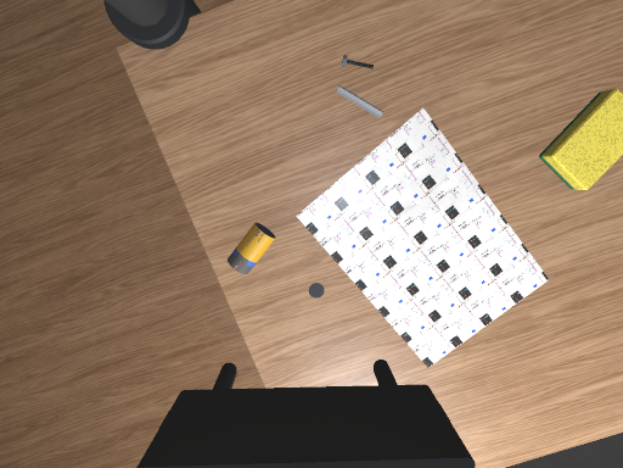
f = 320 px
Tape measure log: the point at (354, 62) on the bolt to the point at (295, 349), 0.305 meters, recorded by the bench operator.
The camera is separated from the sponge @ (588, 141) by 0.308 meters.
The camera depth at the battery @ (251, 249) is 0.318 meters.
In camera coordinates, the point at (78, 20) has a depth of 0.813 meters.
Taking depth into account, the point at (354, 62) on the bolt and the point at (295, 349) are 0.305 meters apart.
